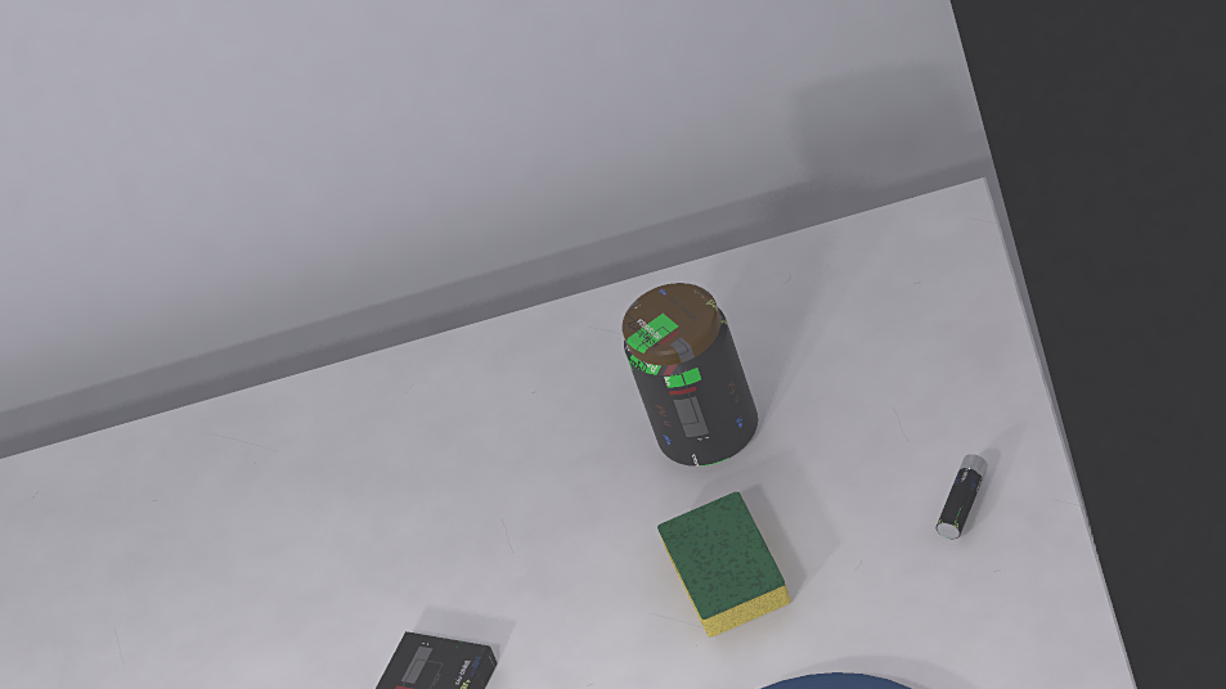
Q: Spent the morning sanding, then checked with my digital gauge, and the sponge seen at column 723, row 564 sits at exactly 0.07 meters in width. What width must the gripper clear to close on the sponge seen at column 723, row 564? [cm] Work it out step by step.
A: Actual span = 7.0 cm (as stated)
So the width is 7.0 cm.
